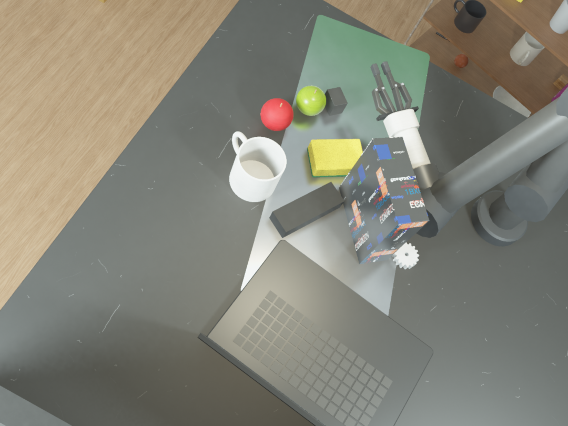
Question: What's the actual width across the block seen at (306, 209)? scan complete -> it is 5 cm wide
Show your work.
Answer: Actual size ≈ 5.0 cm, as given
So the width is 5.0 cm.
